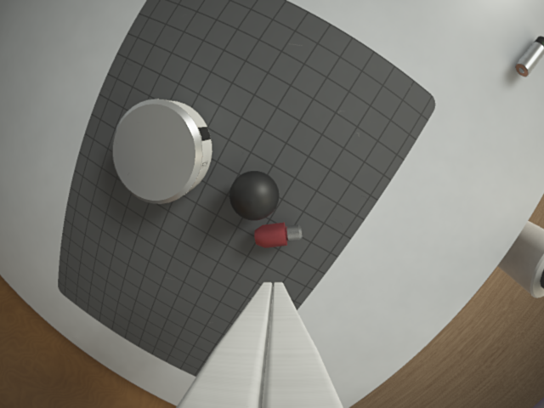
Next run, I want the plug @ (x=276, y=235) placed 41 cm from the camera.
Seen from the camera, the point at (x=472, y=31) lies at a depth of 18 cm.
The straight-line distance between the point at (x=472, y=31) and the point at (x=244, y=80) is 23 cm.
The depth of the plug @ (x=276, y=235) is 23 cm.
